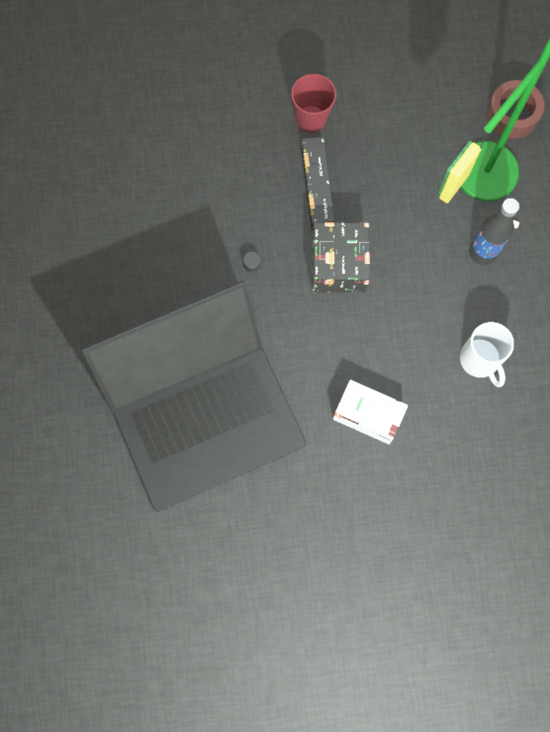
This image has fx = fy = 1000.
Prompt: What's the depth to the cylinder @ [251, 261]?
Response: 2.05 metres.

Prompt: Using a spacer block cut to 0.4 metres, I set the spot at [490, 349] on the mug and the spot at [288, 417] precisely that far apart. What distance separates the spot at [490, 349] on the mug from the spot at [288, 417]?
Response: 0.4 metres.

